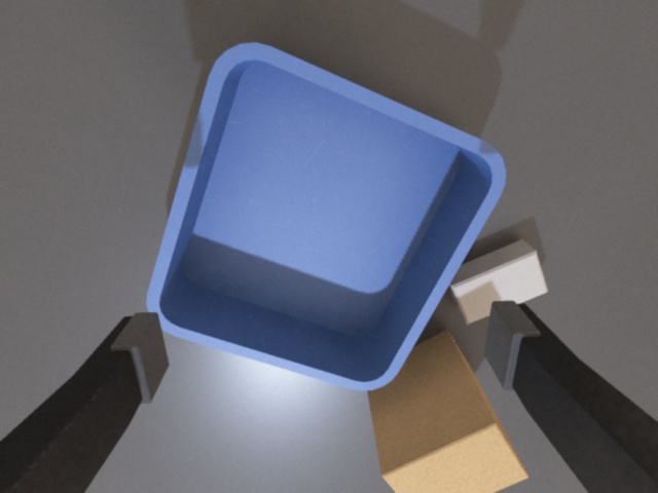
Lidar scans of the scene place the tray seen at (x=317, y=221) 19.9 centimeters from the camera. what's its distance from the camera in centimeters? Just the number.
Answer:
19.9
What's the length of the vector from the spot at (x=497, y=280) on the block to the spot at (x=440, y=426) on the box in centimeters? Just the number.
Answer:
7.1
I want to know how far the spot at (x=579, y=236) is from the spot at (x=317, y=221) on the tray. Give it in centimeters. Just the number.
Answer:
13
